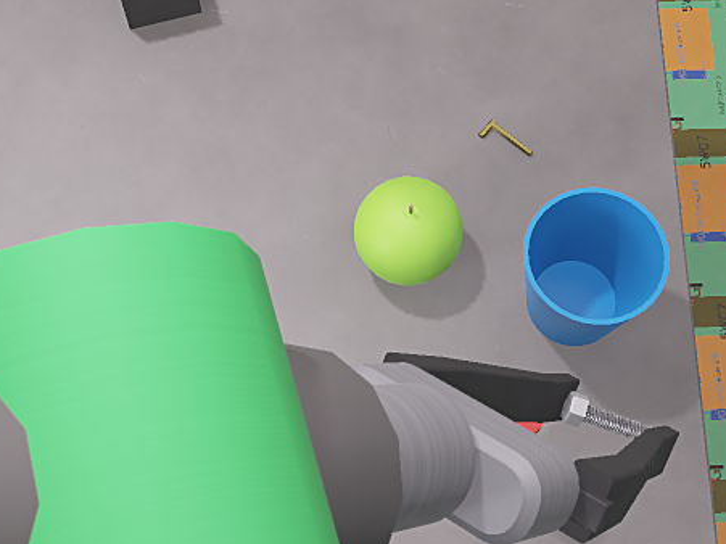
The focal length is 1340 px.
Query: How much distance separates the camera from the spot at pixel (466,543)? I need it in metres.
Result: Around 0.825 m
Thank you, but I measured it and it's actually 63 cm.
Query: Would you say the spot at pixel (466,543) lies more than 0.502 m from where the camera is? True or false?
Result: True
